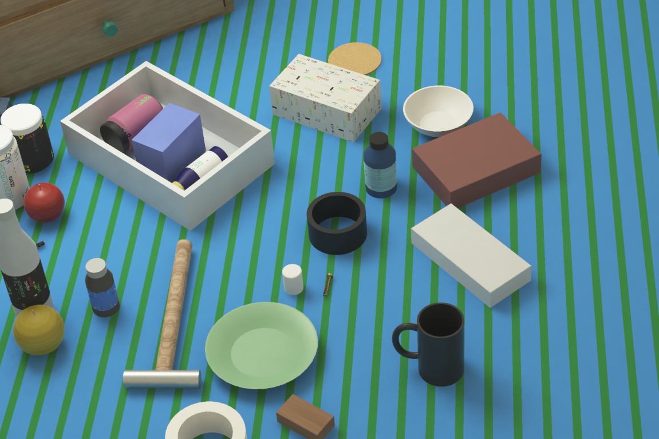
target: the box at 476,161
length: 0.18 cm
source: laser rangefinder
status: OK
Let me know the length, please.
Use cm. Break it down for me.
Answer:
0.18 cm can't be right, so I'll go by the picture.
Distance ≈ 235.5 cm
Endpoints: (425, 182), (526, 139)
Size in pixels = √((526 - 425)² + (182 - 139)²) = 110 px
Focal length ≈ 1450 px
Physical size = distance · size in pixels / focal length = 235.5 · 110 / 1450 = 17.9 cm
